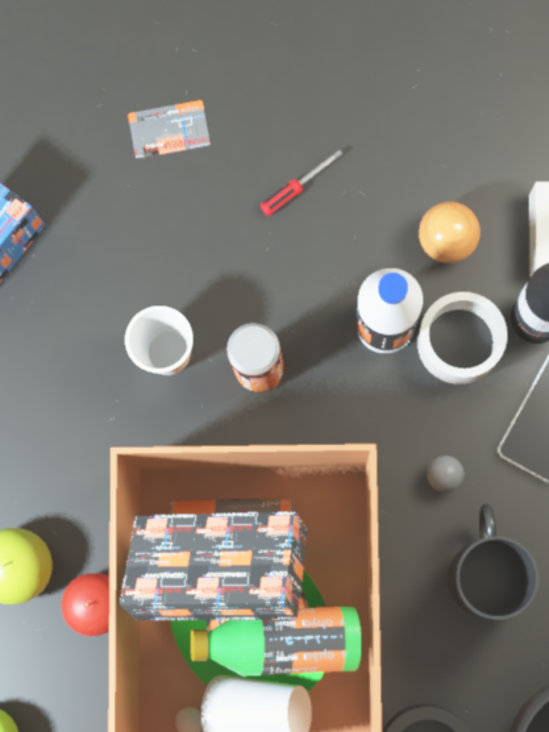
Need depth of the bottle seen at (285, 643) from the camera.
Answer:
Approx. 1.29m.
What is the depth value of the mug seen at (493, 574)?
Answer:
Approx. 1.46m.
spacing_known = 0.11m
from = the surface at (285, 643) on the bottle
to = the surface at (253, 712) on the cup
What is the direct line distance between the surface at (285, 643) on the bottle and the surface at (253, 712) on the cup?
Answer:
0.11m.
